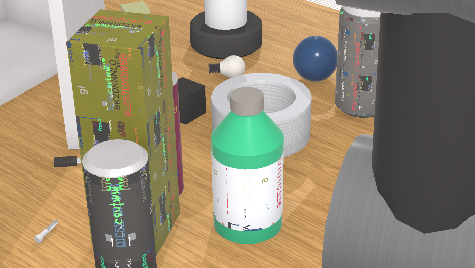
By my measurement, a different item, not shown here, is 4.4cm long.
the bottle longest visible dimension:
15cm
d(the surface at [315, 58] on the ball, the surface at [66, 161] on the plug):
33cm
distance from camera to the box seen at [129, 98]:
71cm
